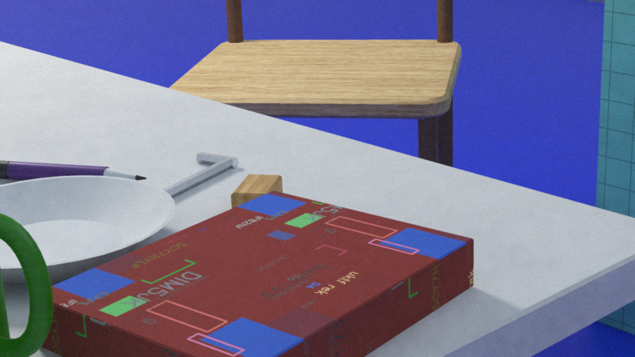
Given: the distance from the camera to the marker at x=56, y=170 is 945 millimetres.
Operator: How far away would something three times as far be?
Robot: 2835 millimetres
